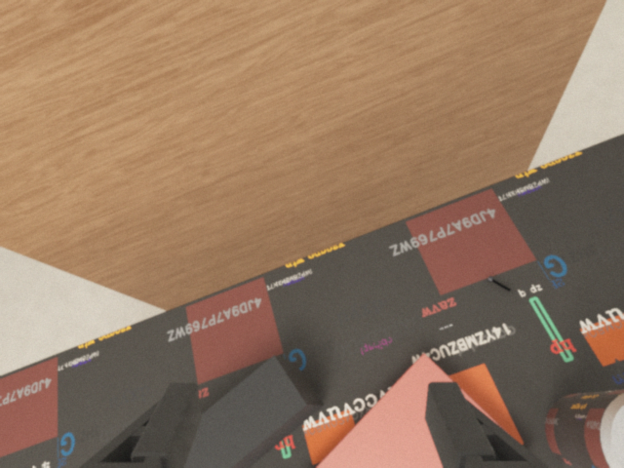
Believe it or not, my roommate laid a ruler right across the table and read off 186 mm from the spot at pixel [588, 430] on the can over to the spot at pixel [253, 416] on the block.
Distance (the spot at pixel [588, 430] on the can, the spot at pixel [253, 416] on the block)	186 mm.
